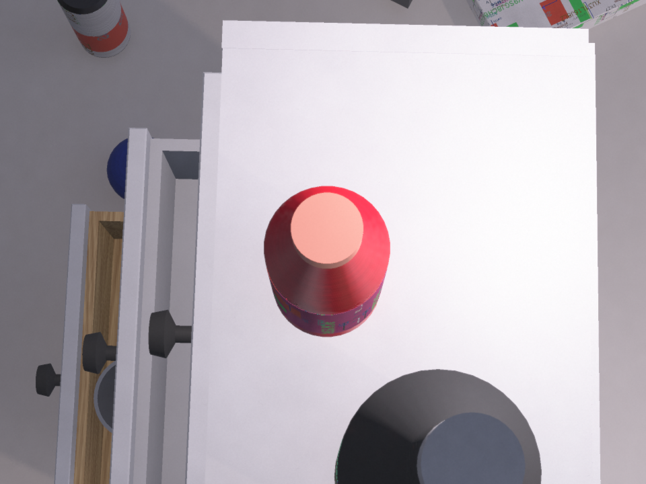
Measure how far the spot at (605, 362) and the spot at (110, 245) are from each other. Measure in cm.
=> Around 49.4cm.
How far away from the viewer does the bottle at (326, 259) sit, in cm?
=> 55.1cm.
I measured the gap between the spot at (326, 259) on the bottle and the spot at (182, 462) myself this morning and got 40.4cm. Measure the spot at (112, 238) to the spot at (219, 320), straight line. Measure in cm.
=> 50.3cm
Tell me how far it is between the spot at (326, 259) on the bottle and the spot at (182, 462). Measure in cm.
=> 40.4cm
